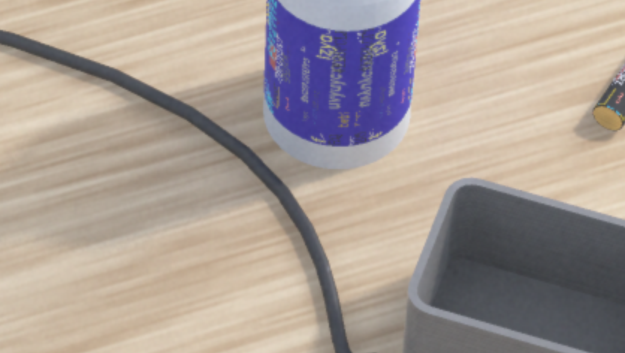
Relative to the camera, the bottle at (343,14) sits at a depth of 1.29 m.
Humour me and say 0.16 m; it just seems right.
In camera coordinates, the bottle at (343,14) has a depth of 1.29 m.
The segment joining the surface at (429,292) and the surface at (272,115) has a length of 0.11 m.
